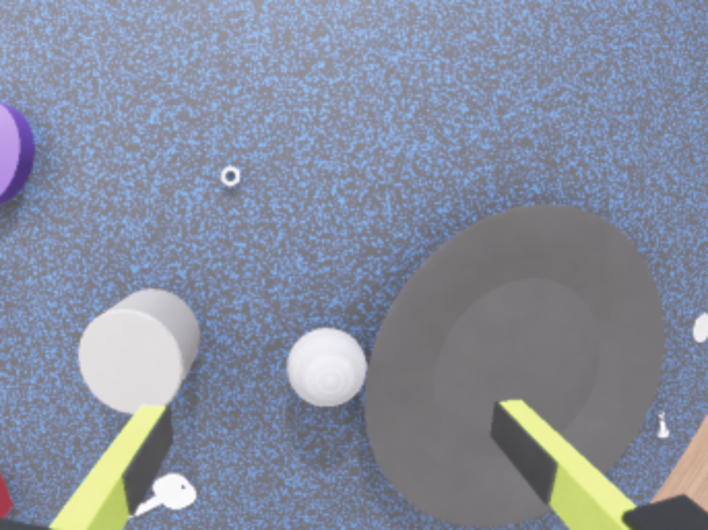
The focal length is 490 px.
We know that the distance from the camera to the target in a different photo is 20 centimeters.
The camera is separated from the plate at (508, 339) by 29 centimeters.
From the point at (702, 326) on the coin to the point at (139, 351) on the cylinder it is 40 centimeters.
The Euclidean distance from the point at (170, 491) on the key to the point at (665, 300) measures 37 centimeters.
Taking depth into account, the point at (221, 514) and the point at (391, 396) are 14 centimeters apart.
